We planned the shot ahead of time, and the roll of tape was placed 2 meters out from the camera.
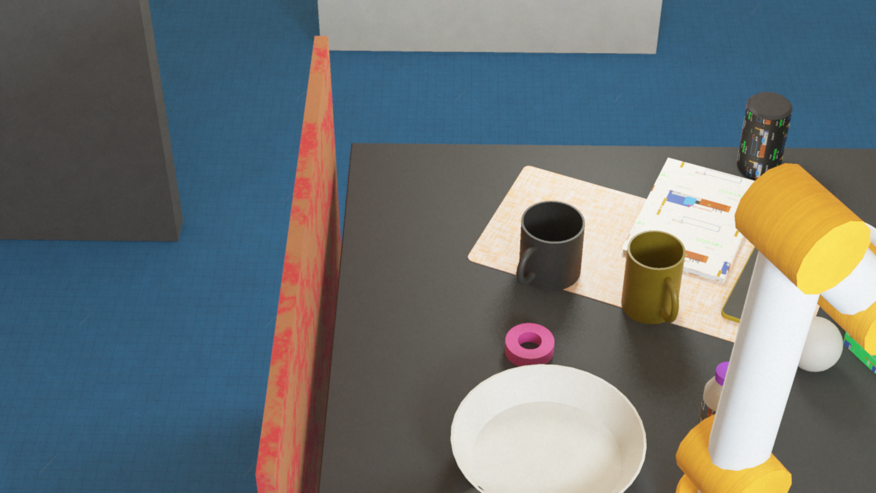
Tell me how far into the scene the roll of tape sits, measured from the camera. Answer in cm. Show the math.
Depth ≈ 200.0 cm, as given
Answer: 200.0 cm
